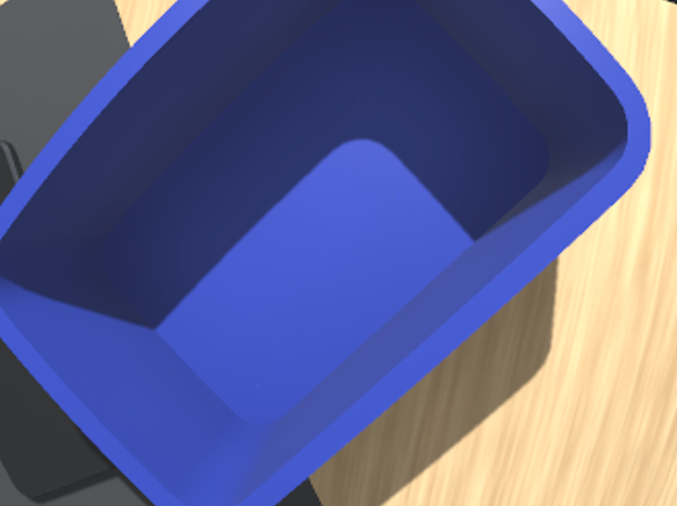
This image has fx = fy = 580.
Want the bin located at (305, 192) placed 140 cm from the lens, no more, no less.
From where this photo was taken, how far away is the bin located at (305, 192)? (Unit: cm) 21.3 cm
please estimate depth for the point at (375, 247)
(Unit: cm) 21.2 cm
